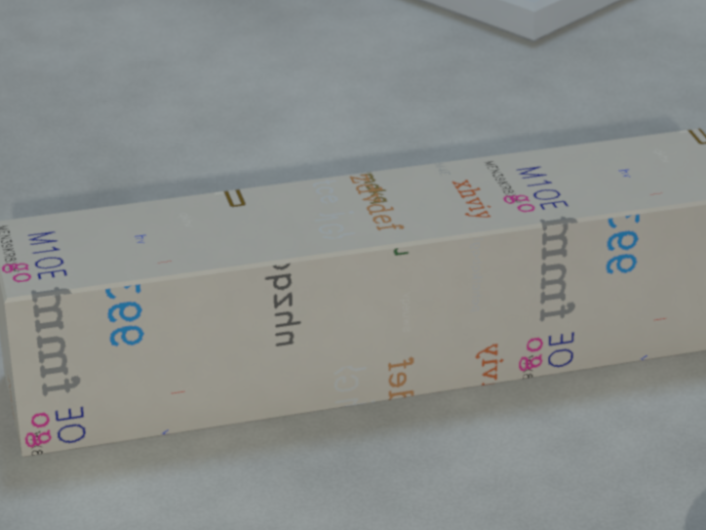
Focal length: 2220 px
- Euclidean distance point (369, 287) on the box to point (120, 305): 6 centimetres
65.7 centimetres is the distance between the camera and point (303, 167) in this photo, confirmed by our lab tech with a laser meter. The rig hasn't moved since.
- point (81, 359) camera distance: 52 centimetres
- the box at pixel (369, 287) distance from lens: 53 centimetres
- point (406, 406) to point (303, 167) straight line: 13.1 centimetres
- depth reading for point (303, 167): 65.7 centimetres
